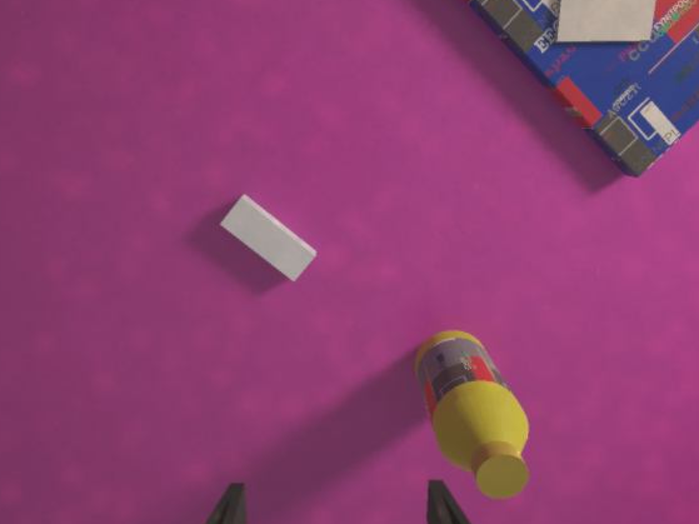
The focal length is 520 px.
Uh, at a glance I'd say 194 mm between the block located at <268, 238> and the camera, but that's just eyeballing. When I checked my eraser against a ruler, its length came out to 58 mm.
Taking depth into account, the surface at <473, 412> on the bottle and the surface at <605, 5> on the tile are 276 mm apart.
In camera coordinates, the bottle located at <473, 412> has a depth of 320 mm.
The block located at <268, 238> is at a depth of 385 mm.
